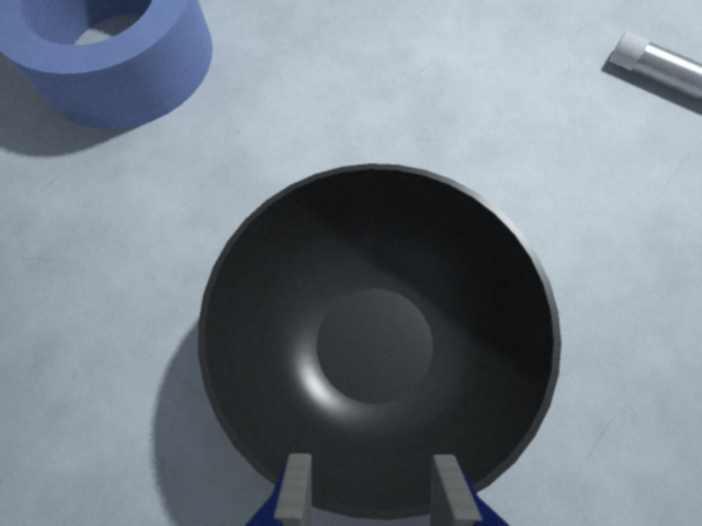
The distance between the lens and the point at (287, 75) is 31.8 cm.
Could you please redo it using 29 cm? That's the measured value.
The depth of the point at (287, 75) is 29 cm.
